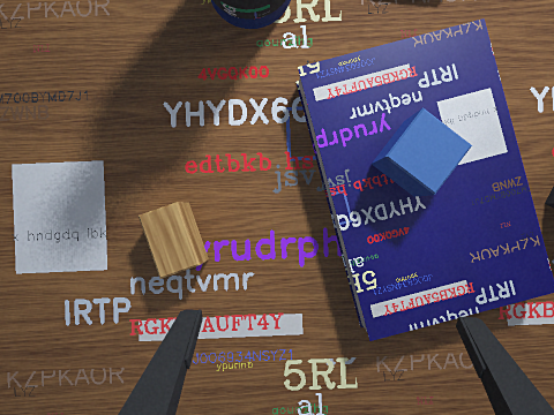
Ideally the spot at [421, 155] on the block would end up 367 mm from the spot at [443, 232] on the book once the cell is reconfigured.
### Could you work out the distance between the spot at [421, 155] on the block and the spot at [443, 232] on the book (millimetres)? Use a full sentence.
The vector from the spot at [421, 155] on the block to the spot at [443, 232] on the book has a length of 64 mm.

